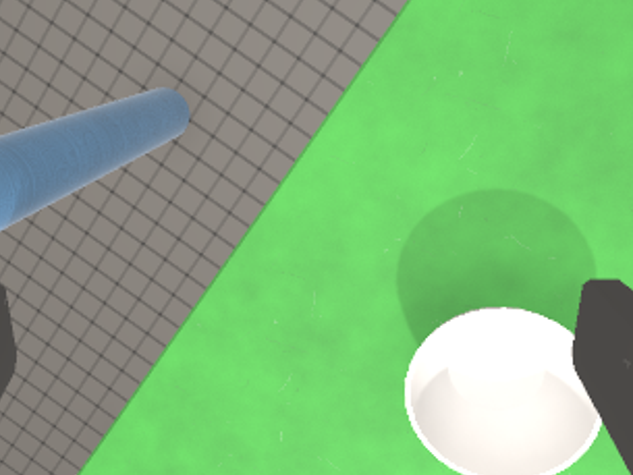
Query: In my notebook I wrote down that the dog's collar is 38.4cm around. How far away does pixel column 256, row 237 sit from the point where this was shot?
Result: 42.5cm
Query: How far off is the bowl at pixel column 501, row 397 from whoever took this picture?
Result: 43.2cm
